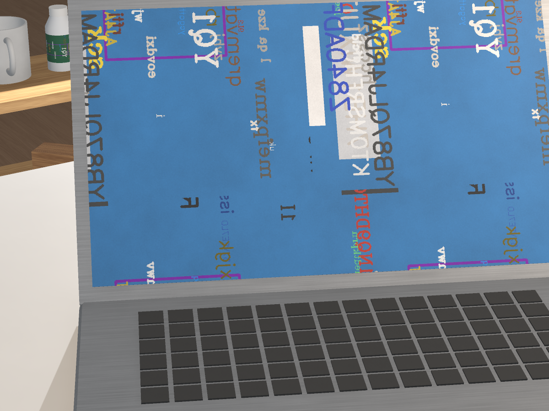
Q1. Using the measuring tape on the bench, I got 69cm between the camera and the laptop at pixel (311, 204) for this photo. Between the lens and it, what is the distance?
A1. 69cm

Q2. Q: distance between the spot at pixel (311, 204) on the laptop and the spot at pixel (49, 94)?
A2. 97.4cm

